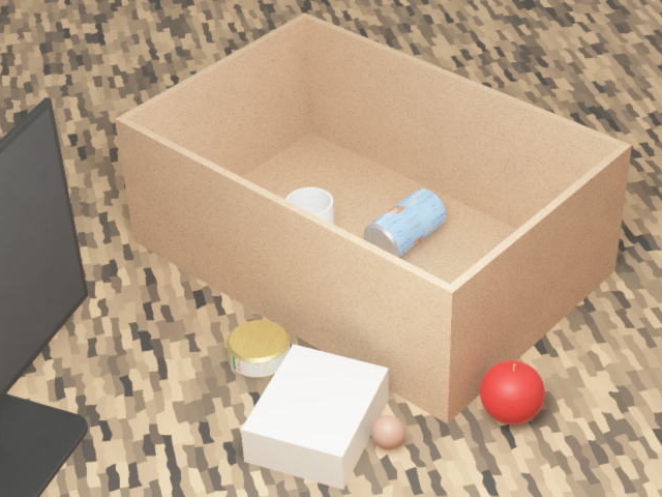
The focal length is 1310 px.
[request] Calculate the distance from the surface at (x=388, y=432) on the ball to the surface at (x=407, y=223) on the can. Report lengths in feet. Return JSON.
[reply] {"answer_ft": 1.3}
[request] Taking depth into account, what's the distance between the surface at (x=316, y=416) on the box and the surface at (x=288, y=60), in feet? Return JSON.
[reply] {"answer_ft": 2.3}
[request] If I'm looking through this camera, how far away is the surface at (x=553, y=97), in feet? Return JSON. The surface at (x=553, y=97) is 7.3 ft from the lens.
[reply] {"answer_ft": 7.3}
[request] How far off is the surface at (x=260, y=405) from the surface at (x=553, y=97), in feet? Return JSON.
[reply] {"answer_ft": 3}
